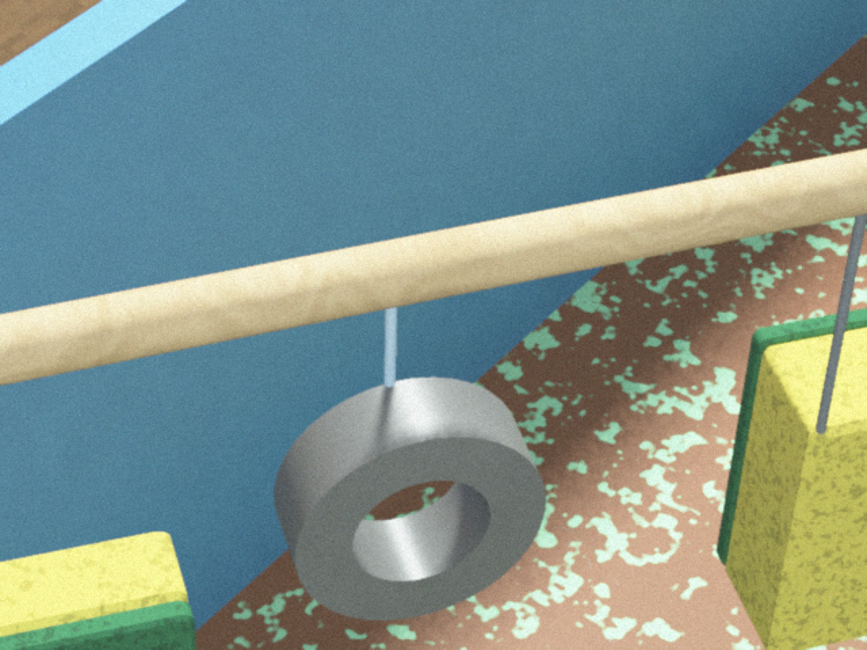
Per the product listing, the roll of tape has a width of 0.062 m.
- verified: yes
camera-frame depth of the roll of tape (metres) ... 0.577
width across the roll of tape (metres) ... 0.062
